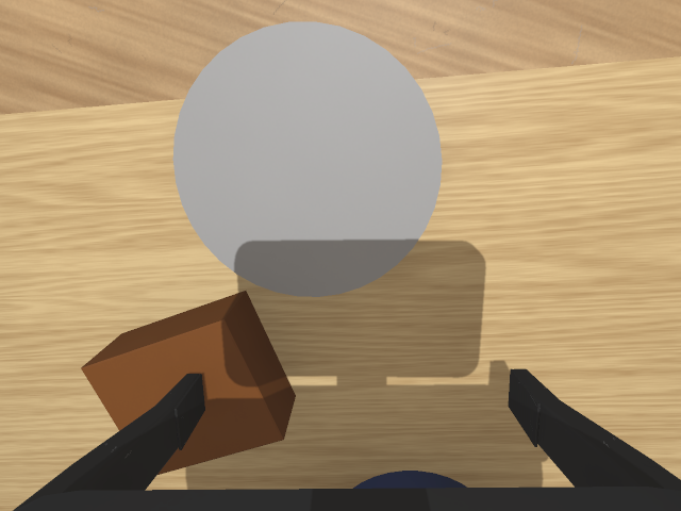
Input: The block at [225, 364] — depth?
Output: 13.5 cm
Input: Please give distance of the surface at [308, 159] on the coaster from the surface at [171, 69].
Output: 5.1 cm
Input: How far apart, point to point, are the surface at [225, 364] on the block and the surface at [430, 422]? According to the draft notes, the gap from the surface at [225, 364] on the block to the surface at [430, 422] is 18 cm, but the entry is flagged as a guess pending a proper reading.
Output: 8.4 cm
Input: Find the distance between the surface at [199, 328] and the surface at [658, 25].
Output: 16.1 cm
